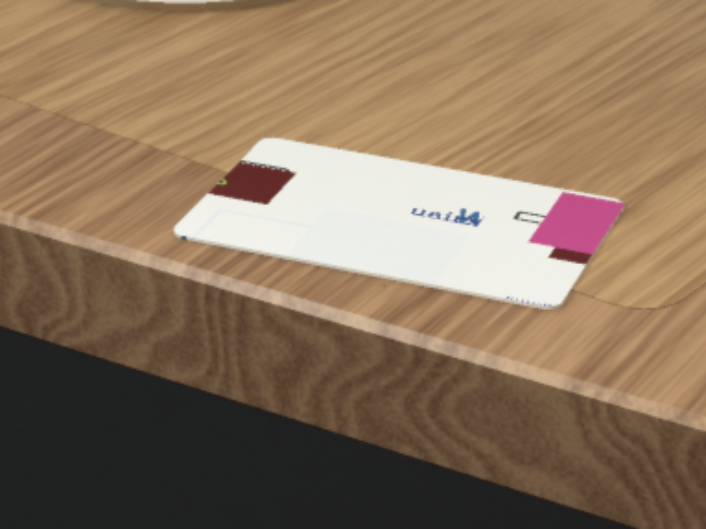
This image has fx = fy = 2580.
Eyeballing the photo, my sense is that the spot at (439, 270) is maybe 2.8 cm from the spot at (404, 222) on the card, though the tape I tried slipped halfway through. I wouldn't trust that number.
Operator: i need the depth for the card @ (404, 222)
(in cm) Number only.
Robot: 55.5
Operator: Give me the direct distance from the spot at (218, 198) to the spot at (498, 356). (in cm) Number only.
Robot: 8.8
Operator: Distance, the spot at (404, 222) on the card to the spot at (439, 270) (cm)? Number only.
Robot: 2.3
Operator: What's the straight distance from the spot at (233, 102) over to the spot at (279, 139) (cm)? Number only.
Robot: 2.5
